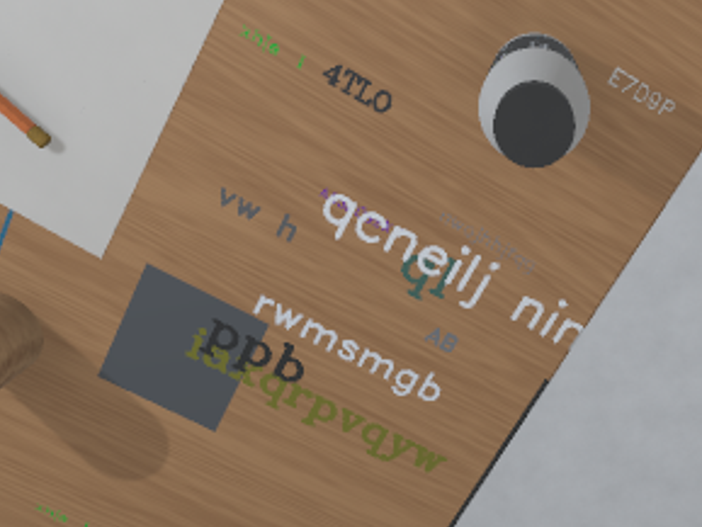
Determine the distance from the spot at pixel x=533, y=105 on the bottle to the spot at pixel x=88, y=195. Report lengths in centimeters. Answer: 28.9cm
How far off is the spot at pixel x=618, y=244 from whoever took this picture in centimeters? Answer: 46.3cm
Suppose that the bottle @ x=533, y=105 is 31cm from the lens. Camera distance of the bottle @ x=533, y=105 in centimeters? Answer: 31cm
